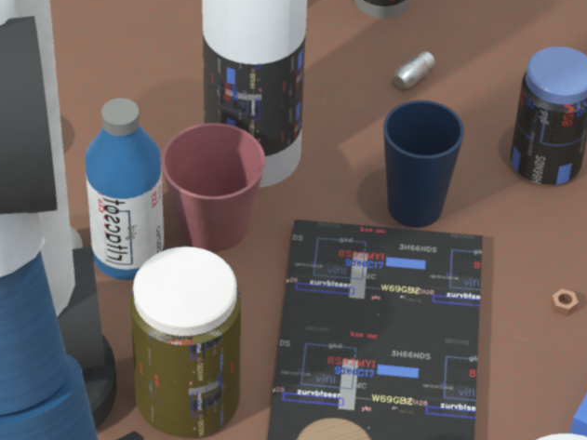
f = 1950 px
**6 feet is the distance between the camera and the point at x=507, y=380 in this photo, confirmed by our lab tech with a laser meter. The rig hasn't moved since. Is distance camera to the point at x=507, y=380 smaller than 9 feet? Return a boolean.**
true

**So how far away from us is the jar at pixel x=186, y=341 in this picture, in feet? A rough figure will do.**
5

